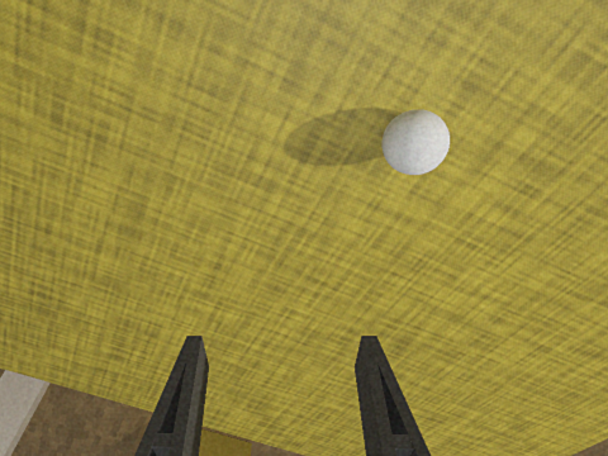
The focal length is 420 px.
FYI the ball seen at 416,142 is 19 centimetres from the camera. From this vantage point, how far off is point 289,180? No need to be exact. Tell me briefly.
The depth is 24 centimetres.

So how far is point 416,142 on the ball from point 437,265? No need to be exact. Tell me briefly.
I get 11 centimetres.

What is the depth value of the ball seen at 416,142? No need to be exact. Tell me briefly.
The depth is 19 centimetres.

